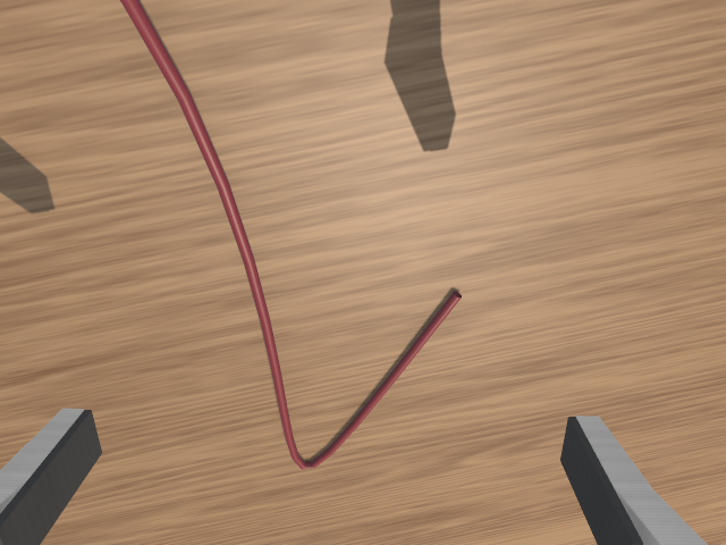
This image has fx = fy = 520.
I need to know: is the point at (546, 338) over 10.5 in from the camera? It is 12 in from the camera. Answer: Yes.
